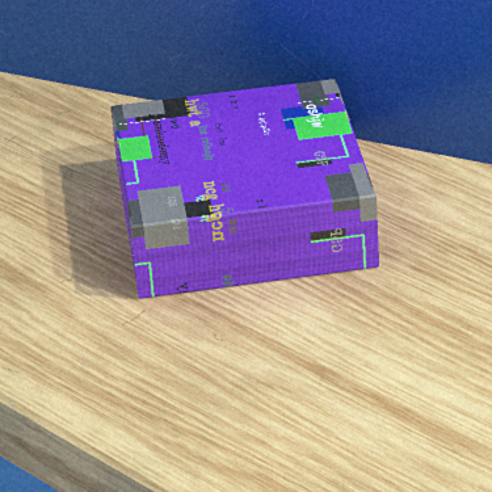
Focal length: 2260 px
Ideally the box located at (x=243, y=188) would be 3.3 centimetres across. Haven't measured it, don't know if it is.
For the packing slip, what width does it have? 8.9 centimetres, roughly.
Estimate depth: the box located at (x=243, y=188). 82.5 centimetres from the camera.
